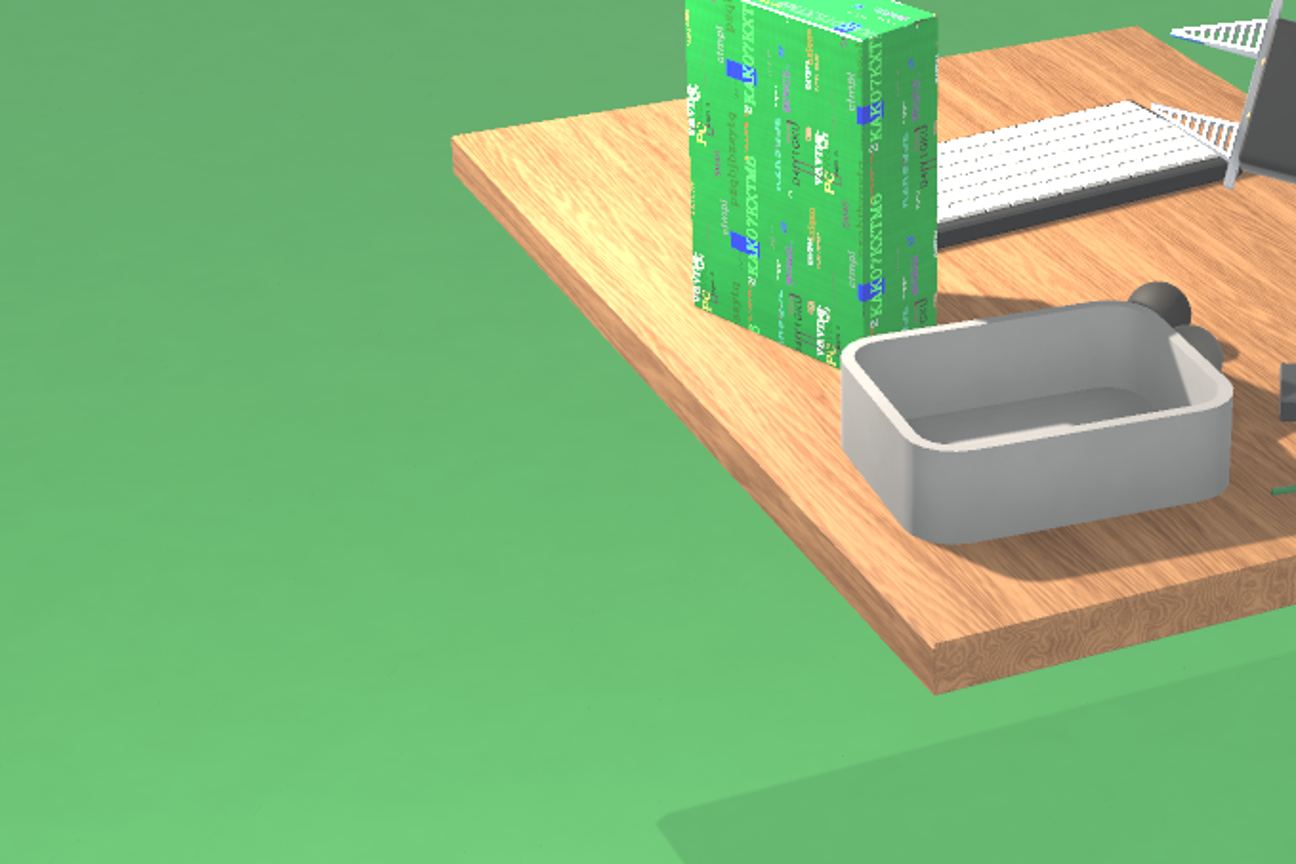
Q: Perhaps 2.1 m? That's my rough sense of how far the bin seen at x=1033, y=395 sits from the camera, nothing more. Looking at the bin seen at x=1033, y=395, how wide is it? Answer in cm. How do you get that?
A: Depth ≈ 172.3 cm
Endpoints: (845, 451), (1231, 390)
Size in pixels = √((1231 - 845)² + (451 - 390)²) = 391 px
Focal length ≈ 3180 px
True size = depth × size in pixels / focal length = 172.3 × 391 / 3180 = 21.2 cm
